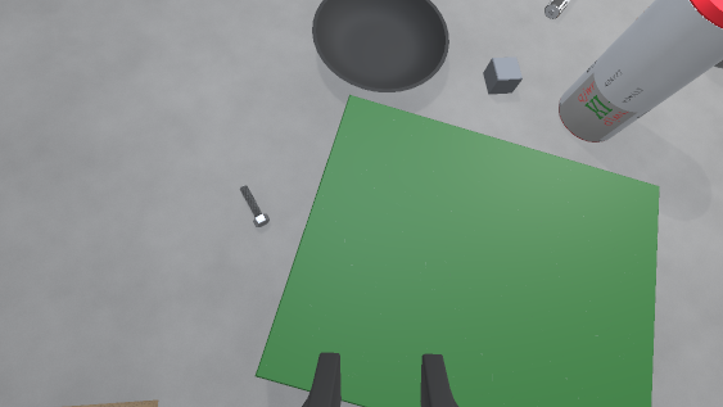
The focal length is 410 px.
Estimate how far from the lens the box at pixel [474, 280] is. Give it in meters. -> Around 0.246 m.
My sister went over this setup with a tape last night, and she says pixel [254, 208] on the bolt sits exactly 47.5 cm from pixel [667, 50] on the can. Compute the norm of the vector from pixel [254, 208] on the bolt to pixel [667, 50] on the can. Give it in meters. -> 0.475 m
